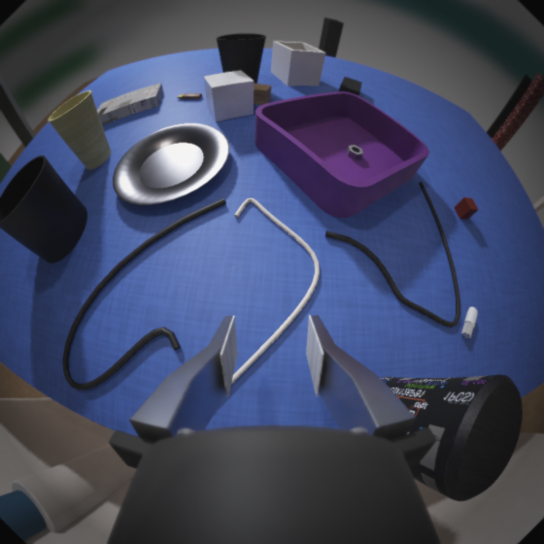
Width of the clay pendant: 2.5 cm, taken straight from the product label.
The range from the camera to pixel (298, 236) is 21.2 cm.
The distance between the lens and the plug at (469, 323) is 18.3 cm.
